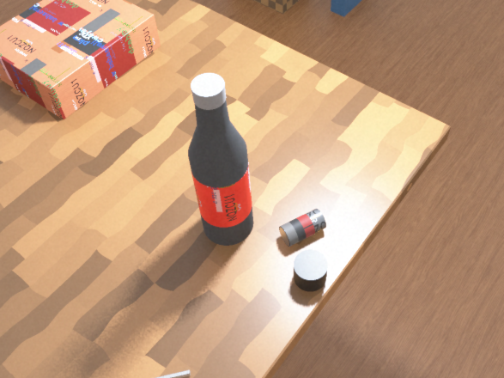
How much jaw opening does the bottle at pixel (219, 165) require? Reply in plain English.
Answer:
Close to 5.7 cm.
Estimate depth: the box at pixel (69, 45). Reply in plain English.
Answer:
Around 81.9 cm.
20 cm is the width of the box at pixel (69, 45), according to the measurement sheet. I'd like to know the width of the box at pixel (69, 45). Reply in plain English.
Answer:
20 cm
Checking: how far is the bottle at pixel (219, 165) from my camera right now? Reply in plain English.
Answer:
That's 57.9 cm.
